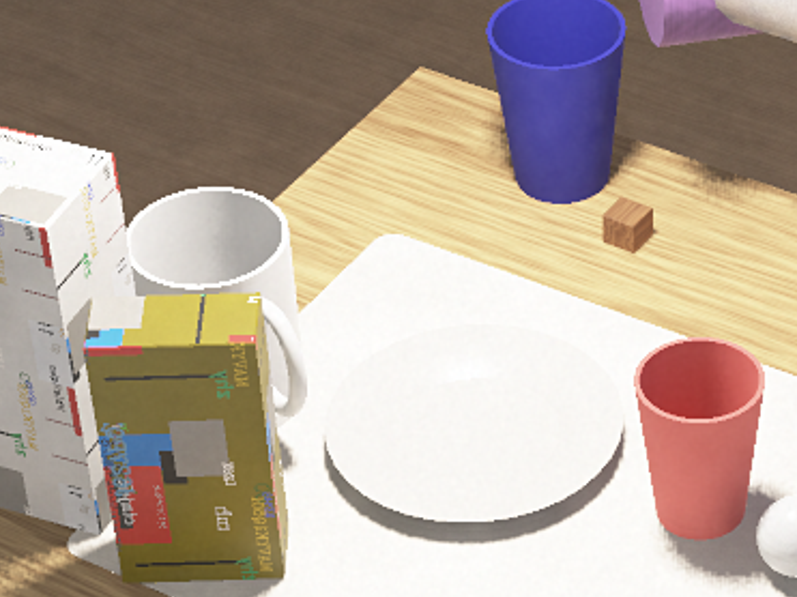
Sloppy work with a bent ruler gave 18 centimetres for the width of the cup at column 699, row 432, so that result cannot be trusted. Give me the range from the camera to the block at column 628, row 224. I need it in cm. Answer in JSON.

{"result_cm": 191}

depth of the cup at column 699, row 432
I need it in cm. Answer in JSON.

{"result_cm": 167}

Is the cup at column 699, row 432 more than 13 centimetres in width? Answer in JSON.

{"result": false}

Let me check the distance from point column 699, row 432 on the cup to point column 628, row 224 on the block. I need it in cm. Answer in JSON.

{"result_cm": 27}

